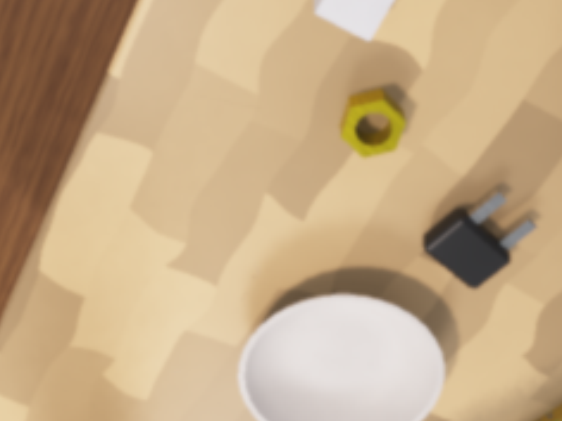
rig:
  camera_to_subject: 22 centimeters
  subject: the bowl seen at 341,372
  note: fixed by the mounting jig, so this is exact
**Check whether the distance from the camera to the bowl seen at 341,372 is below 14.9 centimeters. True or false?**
false

